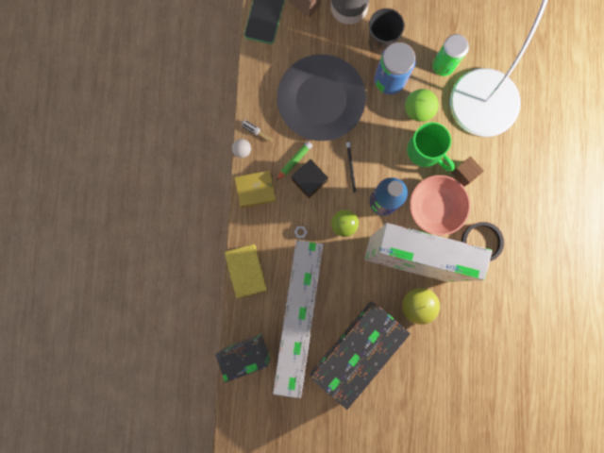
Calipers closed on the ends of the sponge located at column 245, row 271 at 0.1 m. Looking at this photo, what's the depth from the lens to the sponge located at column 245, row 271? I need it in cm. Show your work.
True size = 10.0 cm, as given
Edges: (239, 248), (251, 293)
Size in the image = √((251 - 239)² + (293 - 248)²) = 47 px
Focal length ≈ 660 px
Depth = focal length × true size / size in the image = 660 × 10.0 / 47 = 140.4 cm
